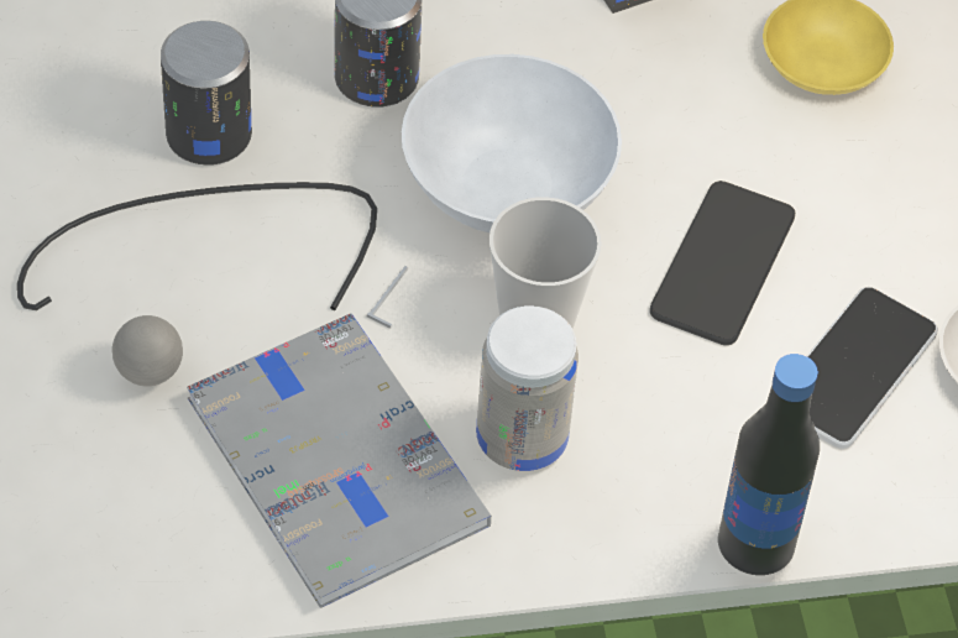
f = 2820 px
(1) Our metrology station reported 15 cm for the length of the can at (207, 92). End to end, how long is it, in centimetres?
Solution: It's 15 cm long.
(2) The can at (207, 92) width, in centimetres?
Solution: 9 cm
